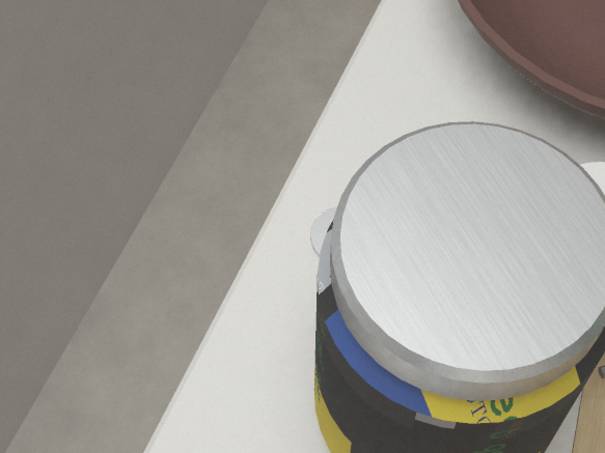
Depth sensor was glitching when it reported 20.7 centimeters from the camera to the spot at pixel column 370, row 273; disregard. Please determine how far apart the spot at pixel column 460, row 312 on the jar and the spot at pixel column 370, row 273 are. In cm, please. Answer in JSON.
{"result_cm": 2.1}
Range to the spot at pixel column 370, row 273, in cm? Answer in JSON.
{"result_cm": 26.1}
